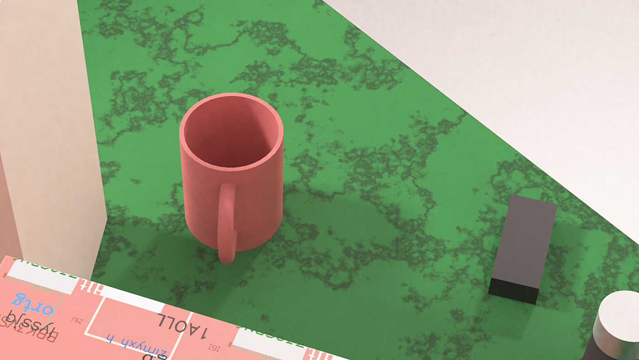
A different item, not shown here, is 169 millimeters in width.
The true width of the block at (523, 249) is 32 millimeters.
